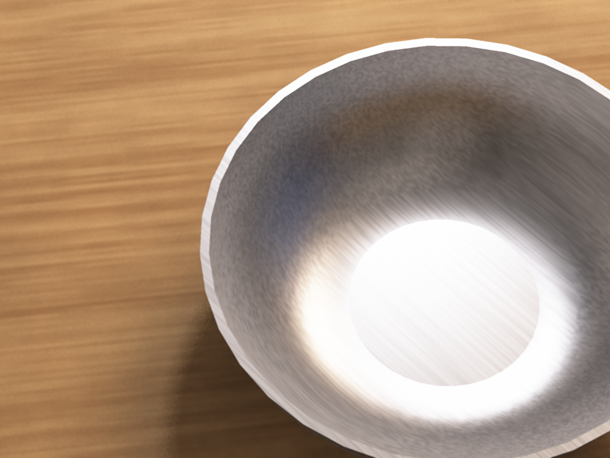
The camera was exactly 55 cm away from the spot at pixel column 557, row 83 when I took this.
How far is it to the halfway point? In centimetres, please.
27.5 cm.
